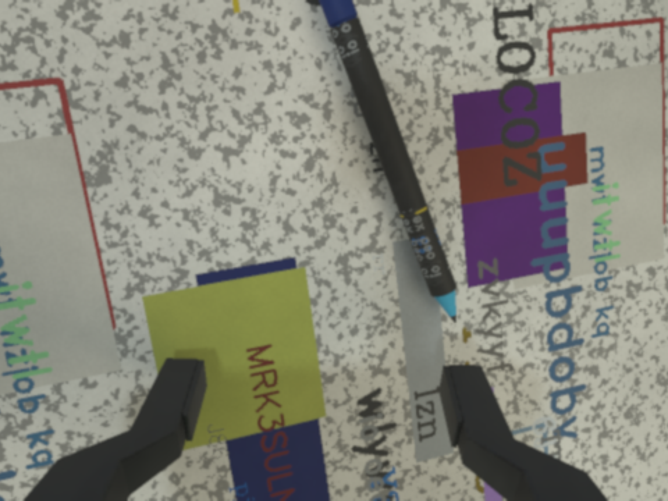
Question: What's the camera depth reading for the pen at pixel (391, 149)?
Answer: 6.1 inches

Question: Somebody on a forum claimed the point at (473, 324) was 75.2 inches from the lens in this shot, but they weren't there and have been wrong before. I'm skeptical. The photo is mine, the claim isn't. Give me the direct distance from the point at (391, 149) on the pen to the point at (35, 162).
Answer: 3.7 inches

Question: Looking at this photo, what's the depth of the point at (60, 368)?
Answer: 5.9 inches

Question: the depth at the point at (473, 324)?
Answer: 7.1 inches

